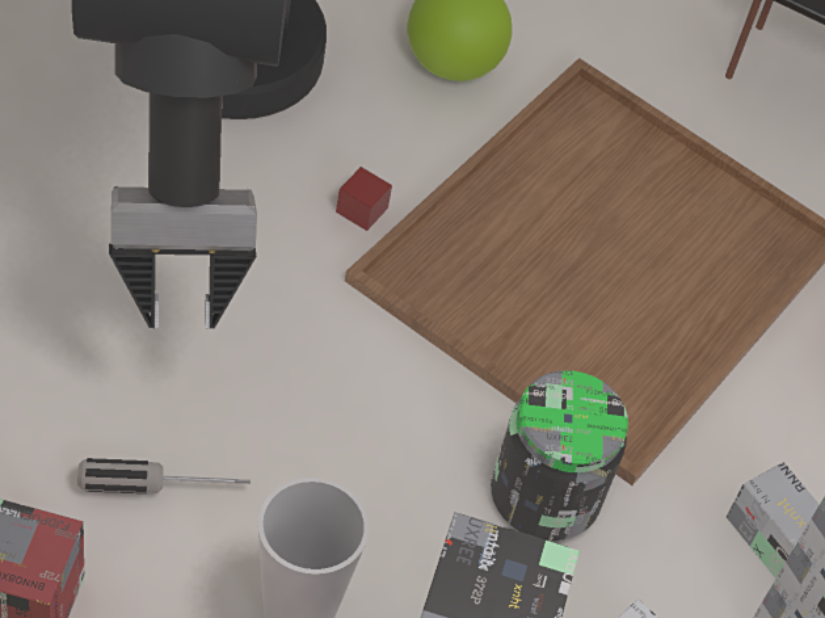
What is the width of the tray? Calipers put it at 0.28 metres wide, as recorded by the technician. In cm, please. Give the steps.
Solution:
Real size = 28.0 cm, as given
Answer: 28.0 cm
